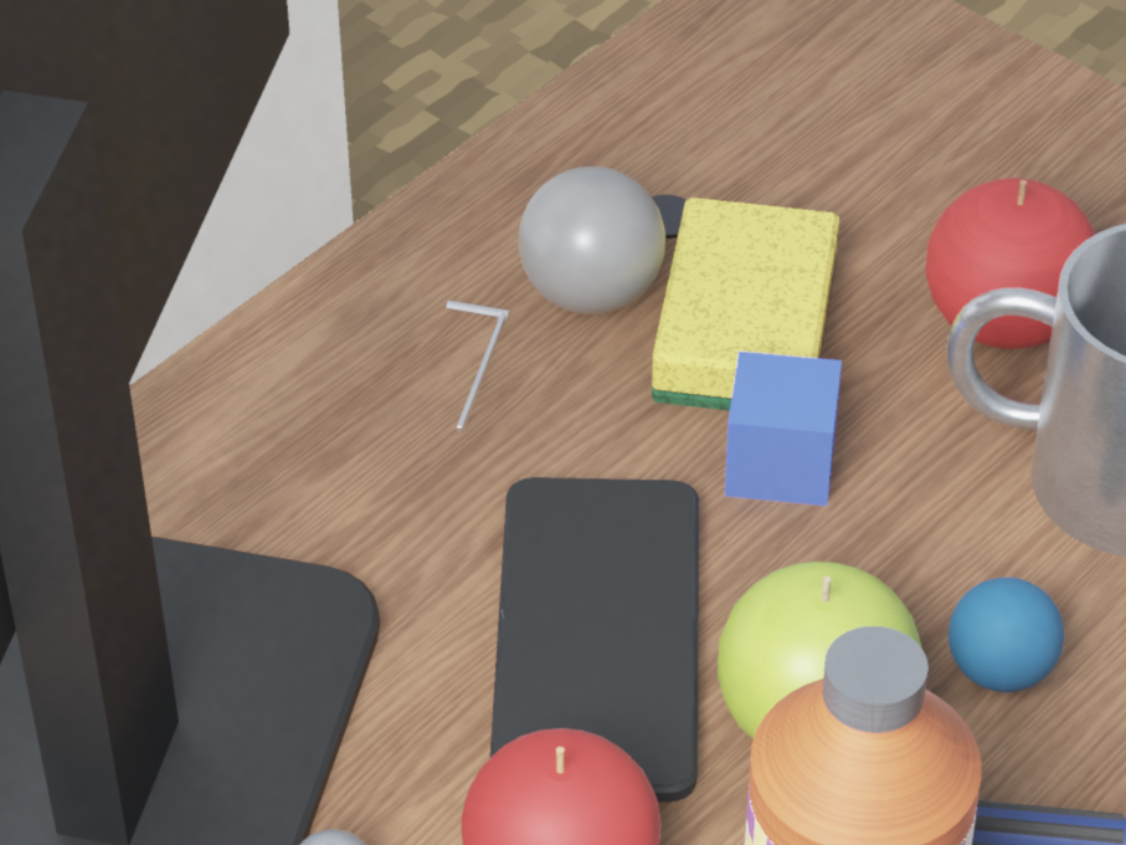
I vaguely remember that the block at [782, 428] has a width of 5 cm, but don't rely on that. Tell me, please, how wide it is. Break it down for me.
Depth ~ 113.5 cm
Edges: (729, 423), (834, 433)
Apparent span = sqrt((834 - 729)**2 + (433 - 423)**2) = 105 px
Focal length ~ 3160 px
Real span = depth * apparent span / focal length = 113.5 * 105 / 3160 = 3.8 cm
